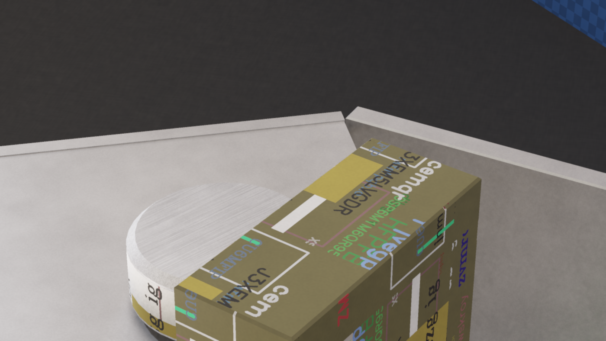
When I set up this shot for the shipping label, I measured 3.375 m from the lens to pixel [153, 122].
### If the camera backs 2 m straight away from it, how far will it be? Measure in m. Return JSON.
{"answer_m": 5.375}

